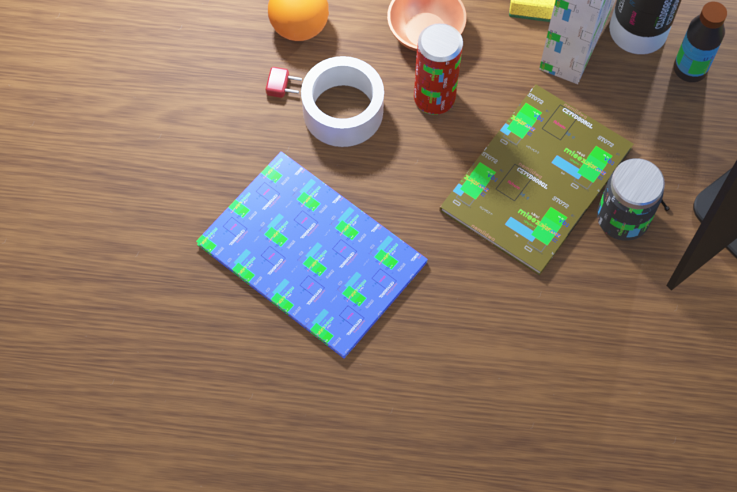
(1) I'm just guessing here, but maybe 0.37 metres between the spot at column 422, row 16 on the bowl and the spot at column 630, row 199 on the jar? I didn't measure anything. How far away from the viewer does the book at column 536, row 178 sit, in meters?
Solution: 1.63 metres
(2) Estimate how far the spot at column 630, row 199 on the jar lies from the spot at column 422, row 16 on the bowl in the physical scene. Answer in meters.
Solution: 0.4 metres
